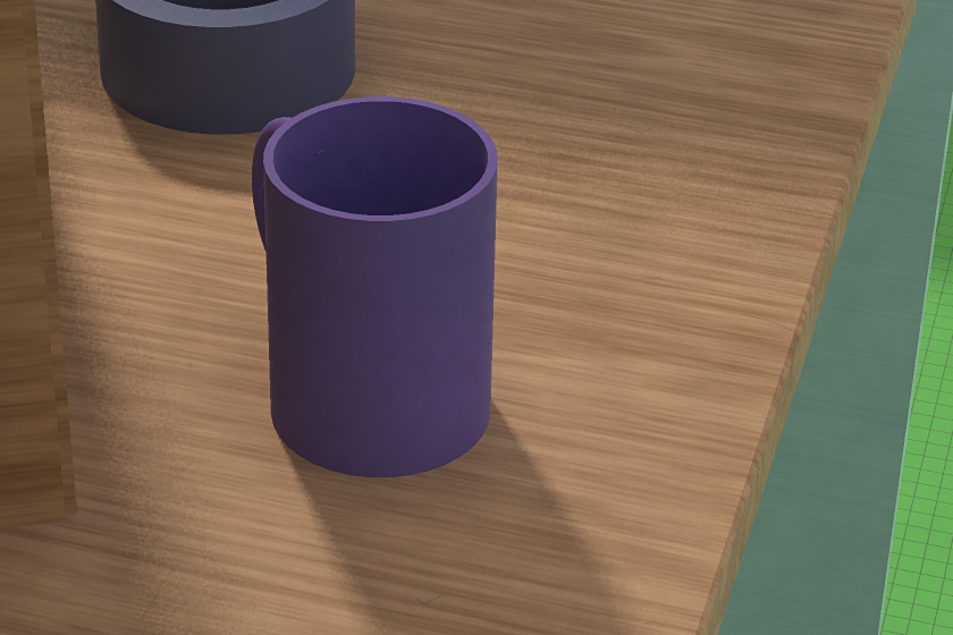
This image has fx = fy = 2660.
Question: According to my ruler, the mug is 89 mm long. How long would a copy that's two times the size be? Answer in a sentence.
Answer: That would be 178 mm.

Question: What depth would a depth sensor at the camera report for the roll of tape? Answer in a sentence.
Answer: Seen from the camera, the roll of tape lies at a depth of 734 mm.

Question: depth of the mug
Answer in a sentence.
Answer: The mug sits 592 mm from the camera.

